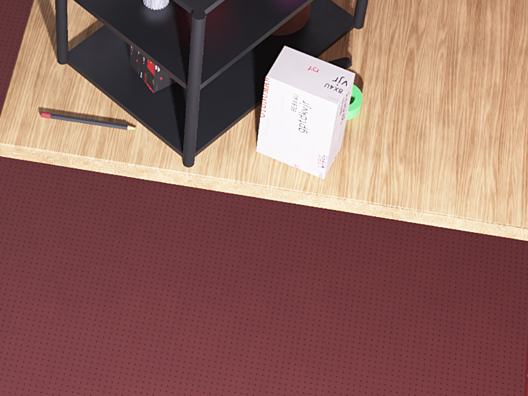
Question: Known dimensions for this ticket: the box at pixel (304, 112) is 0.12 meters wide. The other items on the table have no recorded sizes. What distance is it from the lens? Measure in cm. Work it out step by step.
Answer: Real size = 12.0 cm (given)
Edges: (263, 96), (344, 128)
Apparent size = √((344 - 263)² + (128 - 96)²) = 87 px
Focal length ≈ 1720 px
Distance = focal length × real size / apparent size = 1720 × 12.0 / 87 = 237.2 cm
